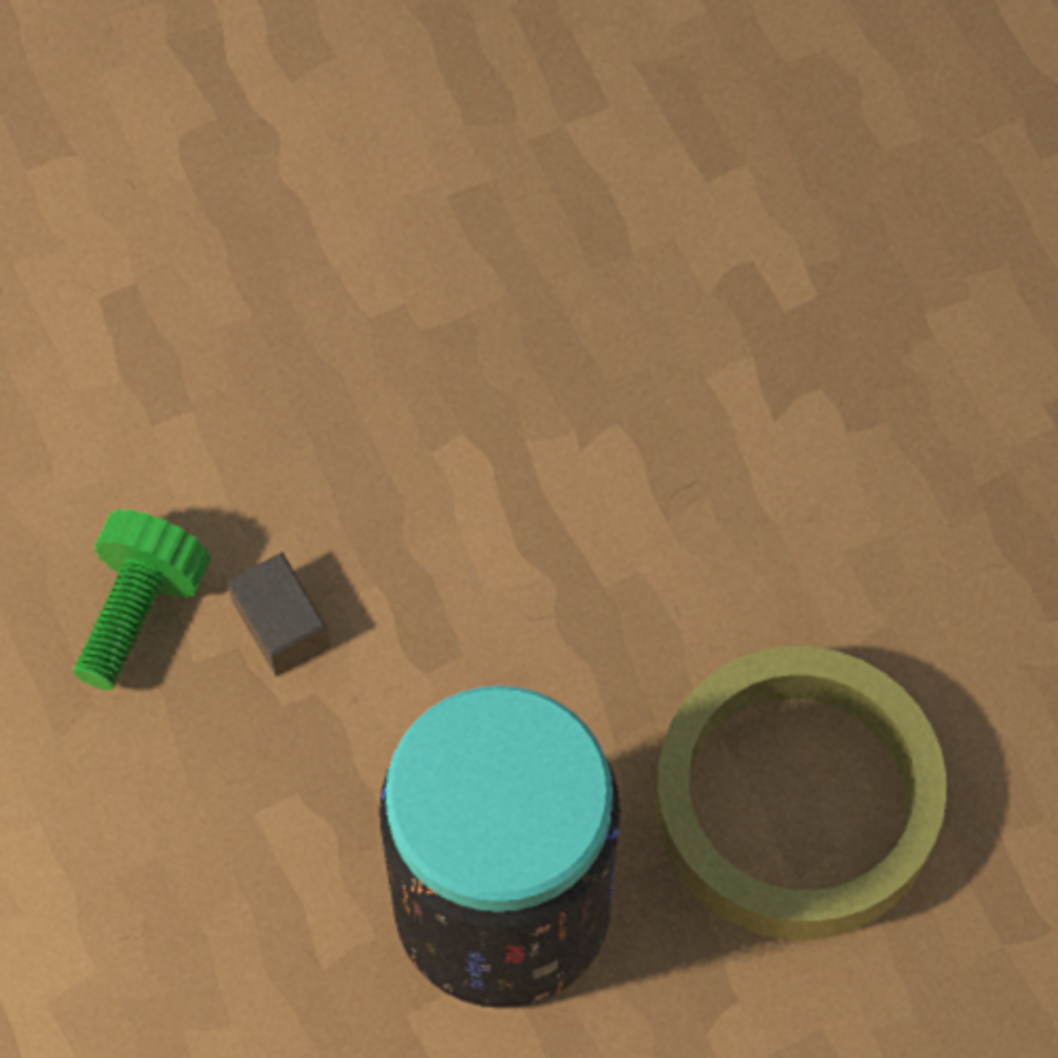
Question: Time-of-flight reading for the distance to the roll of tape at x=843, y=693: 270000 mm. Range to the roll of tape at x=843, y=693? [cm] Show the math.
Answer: 270000 mm can't be right, so I'll go by the picture.
Physical size ≈ 9.7 cm
Endpoints: (655, 792), (945, 792)
Size in pixels = 945 - 655 = 290 px
Focal length ≈ 2890 px
Distance = focal length · physical size / size in pixels = 2890 · 9.7 / 290 = 96.7 cm
